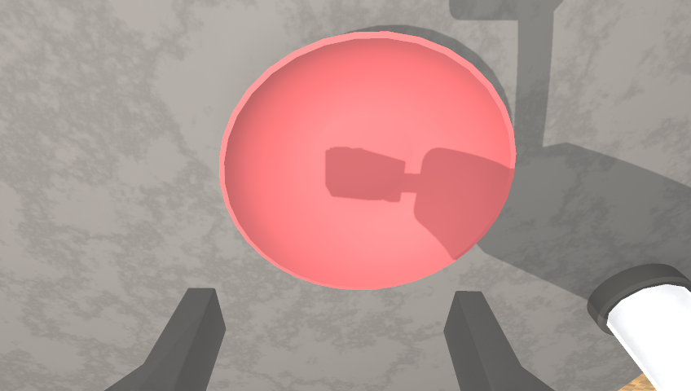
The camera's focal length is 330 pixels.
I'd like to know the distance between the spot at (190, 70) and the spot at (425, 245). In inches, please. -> About 8 in, straight-line.
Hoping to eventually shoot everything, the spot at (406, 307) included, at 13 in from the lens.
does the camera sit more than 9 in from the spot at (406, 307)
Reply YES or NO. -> YES.
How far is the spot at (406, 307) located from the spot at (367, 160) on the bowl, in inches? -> It comes to 7 in.
